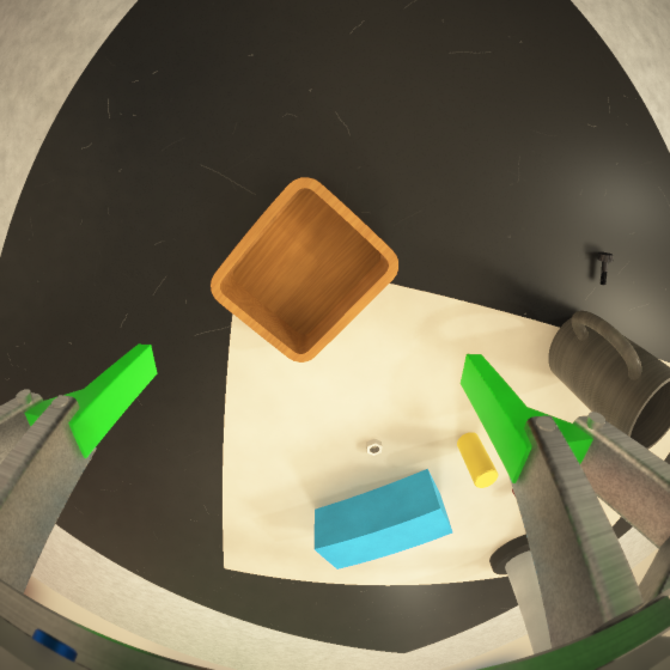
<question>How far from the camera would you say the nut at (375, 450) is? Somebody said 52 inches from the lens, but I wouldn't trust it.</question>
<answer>11.5 inches</answer>
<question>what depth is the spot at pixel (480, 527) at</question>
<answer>14.1 inches</answer>
